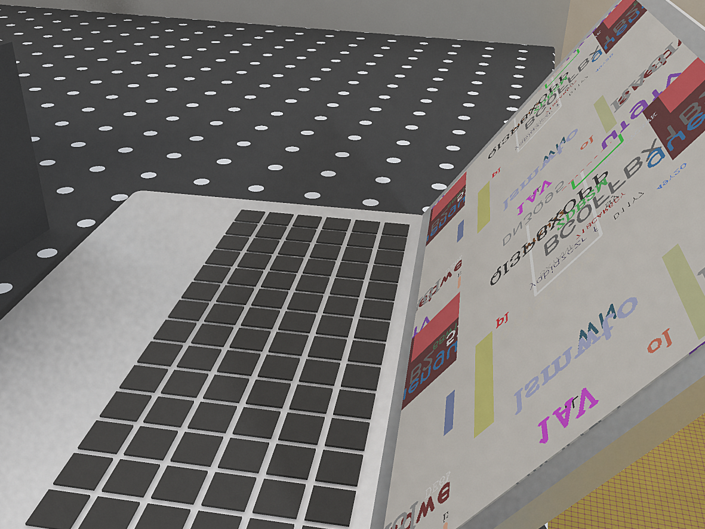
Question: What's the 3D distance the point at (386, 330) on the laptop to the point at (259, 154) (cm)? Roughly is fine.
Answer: A string stretched from the point at (386, 330) on the laptop to the point at (259, 154) would measure 29 cm.

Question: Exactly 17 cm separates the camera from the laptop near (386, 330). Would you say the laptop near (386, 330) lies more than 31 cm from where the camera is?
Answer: no

